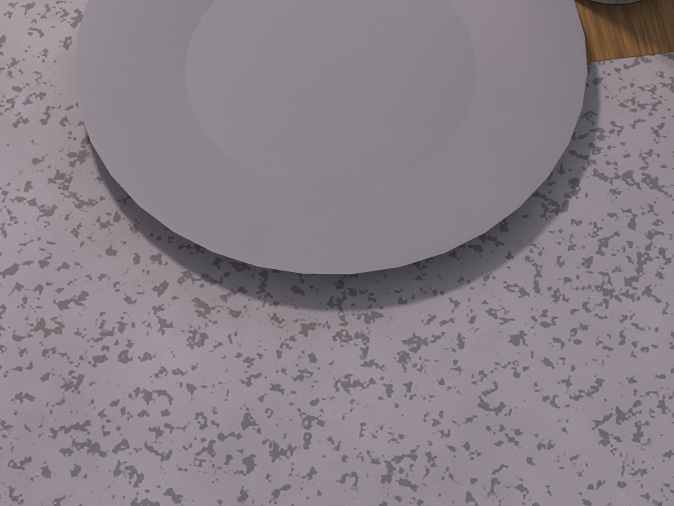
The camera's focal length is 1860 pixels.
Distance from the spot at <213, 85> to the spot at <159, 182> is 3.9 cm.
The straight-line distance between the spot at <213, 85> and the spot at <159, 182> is 3.9 cm.
